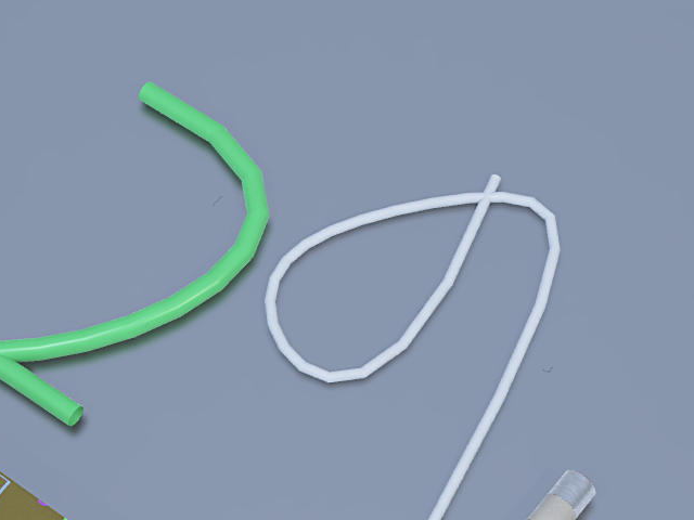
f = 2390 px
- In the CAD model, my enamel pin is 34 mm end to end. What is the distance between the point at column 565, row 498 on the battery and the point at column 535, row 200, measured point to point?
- 102 mm
